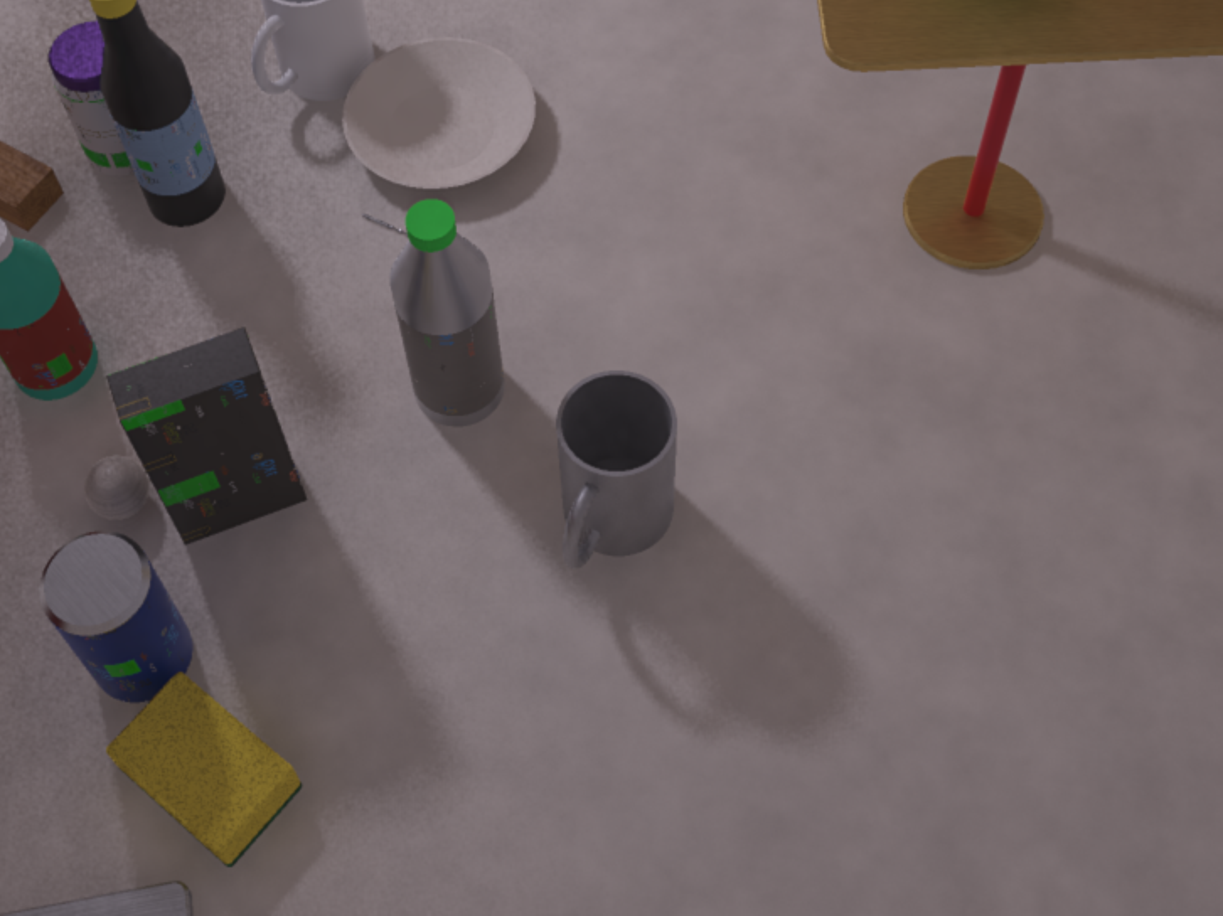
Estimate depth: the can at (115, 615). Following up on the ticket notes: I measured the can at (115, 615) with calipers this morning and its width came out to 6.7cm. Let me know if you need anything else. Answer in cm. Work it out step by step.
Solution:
Physical size = 6.7 cm (from the question)
Edge pixels: (71, 649), (160, 582)
Apparent size = sqrt((160 - 71)^2 + (649 - 582)^2) = 111 px
Focal length: about 1700 px
Depth = focal length * physical size / apparent size = 1700 * 6.7 / 111 = 102.6 cm
